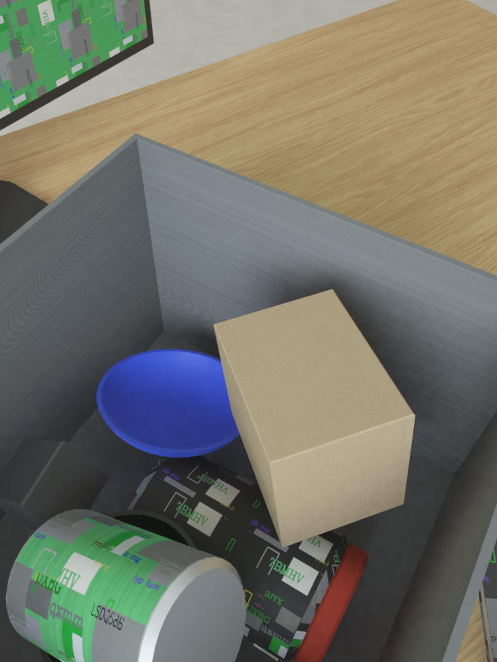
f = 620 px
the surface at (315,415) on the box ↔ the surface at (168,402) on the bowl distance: 181mm.
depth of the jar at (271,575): 373mm.
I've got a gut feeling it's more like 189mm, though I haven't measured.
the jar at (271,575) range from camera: 373mm.
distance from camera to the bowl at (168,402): 465mm.
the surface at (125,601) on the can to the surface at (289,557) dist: 127mm.
